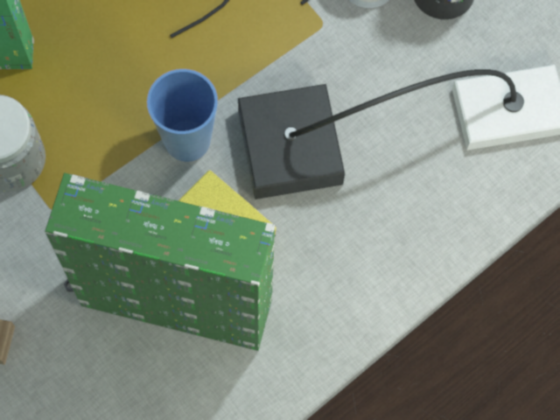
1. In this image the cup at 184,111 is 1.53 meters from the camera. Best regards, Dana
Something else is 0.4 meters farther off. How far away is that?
1.93 meters
